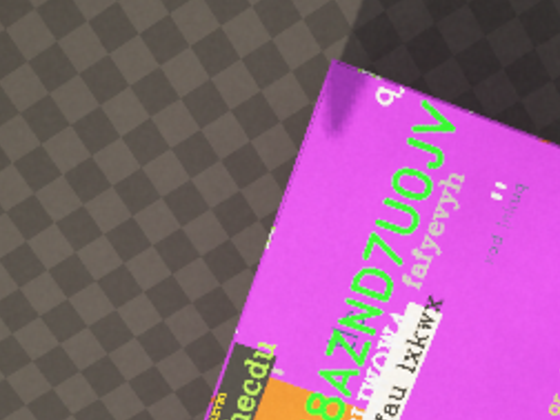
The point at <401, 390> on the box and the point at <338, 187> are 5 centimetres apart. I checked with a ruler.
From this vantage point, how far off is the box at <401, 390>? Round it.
About 16 centimetres

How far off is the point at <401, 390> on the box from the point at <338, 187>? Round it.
5 centimetres

